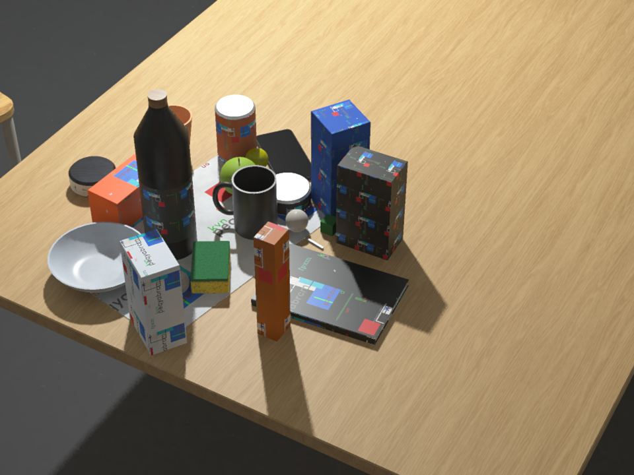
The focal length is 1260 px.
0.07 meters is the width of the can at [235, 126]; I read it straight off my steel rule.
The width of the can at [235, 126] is 0.07 meters.
